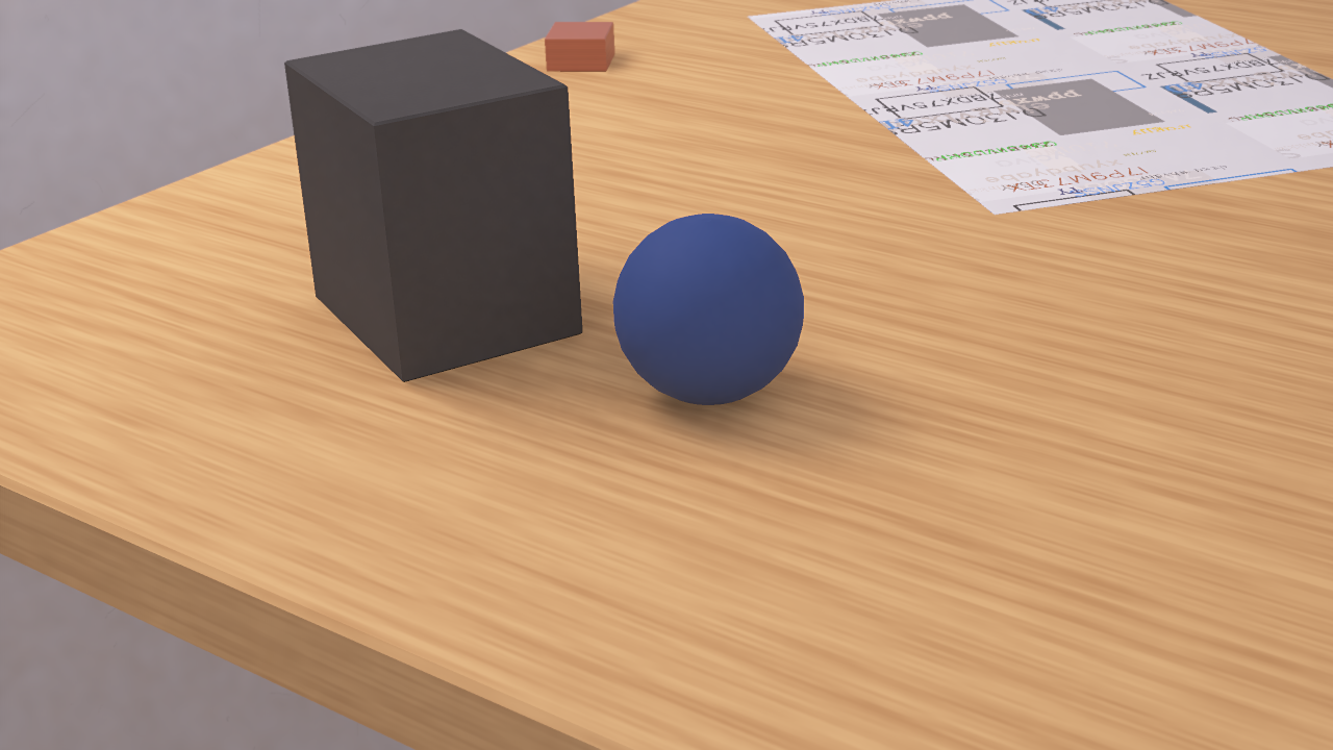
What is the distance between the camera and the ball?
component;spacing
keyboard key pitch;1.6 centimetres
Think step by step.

Physical span ~ 5.5 cm
Edge pixels: (613, 309), (803, 309)
Apparent span = 803 - 613 = 190 px
Focal length ~ 1760 px
Depth = focal length * physical span / apparent span = 1760 * 5.5 / 190 = 50.9 cm
